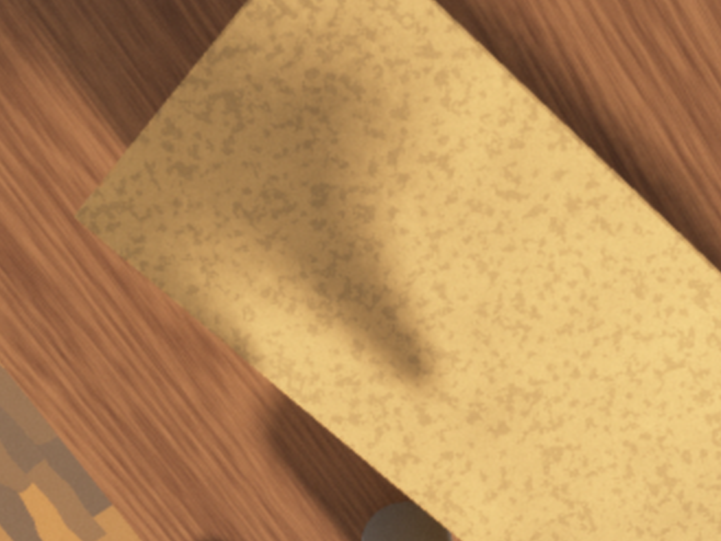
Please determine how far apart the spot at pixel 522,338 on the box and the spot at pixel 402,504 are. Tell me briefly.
Straight line: 3.7in.
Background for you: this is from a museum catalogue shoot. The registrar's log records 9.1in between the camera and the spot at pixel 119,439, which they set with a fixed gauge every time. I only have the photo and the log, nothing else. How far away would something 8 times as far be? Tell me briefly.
It works out to 72.8in.
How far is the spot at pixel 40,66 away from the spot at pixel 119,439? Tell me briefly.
It comes to 4.2in.
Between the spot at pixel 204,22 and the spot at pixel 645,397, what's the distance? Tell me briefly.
Straight line: 5.7in.
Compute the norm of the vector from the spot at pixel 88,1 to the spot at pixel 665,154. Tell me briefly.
I get 6.2in.
